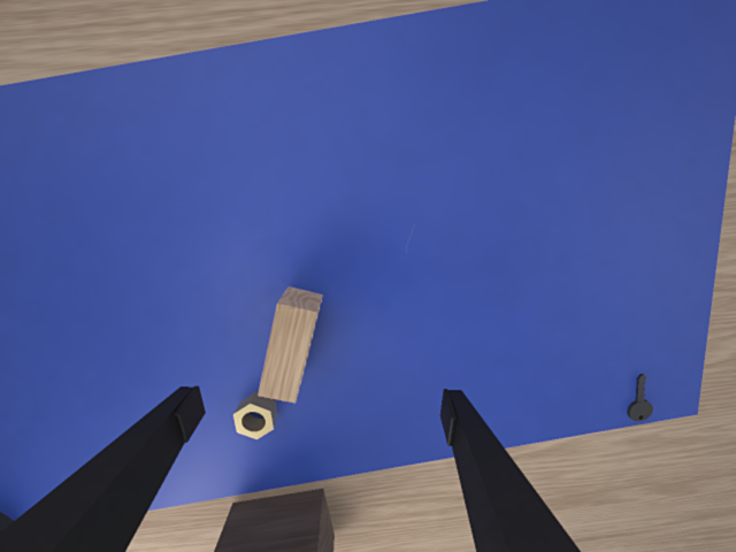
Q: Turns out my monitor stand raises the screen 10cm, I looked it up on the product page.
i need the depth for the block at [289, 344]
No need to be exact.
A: 18cm
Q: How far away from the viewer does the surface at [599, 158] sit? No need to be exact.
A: 20cm
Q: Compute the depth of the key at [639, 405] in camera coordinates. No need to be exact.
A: 25cm
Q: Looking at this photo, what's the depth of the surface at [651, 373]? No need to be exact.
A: 24cm
